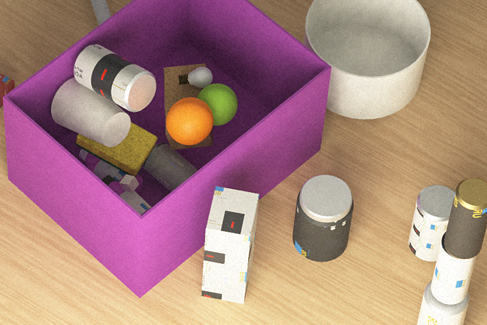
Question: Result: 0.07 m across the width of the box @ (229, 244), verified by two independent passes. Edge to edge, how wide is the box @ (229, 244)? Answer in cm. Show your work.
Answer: Physical size ≈ 7.0 cm (given)
No estimate is needed, so the answer is 7.0 cm.
